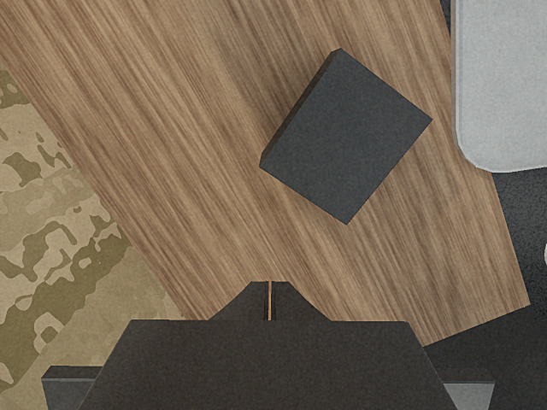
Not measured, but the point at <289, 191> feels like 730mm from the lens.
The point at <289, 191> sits 433mm from the camera.
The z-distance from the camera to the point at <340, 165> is 355mm.
